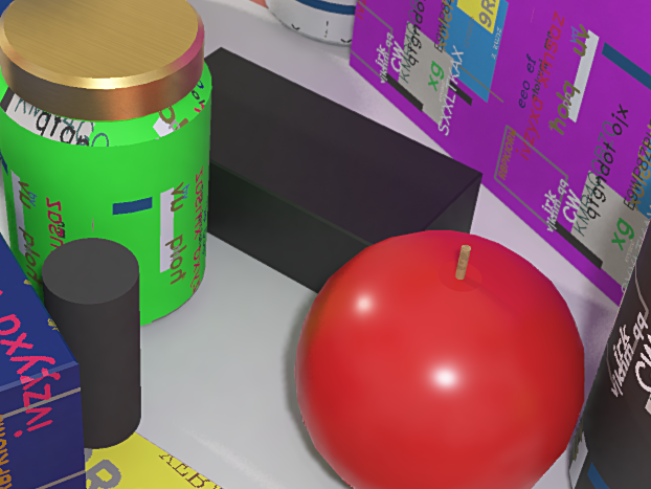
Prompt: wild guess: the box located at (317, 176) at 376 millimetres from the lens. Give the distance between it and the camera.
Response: Estimated at 434 millimetres.

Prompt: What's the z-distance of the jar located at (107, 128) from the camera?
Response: I'd estimate 361 millimetres.

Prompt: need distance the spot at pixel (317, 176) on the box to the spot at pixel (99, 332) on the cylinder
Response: Somewhere around 113 millimetres.

